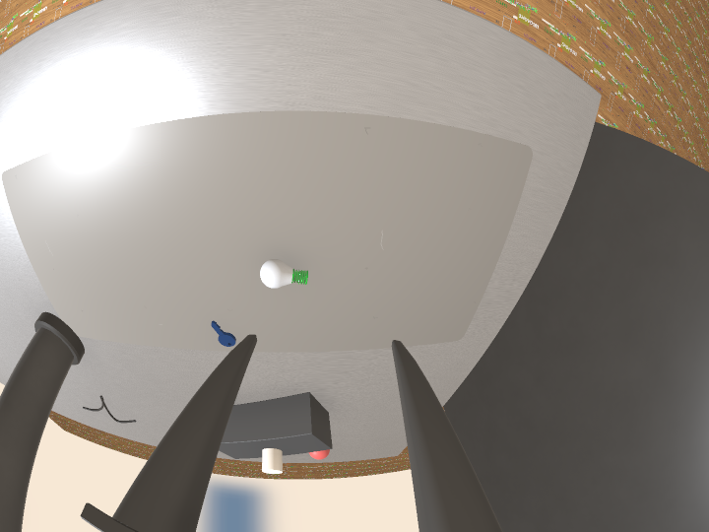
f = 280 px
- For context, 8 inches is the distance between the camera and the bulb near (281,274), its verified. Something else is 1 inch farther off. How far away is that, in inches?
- 9 inches
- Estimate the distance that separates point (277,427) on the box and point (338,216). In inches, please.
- 11 inches
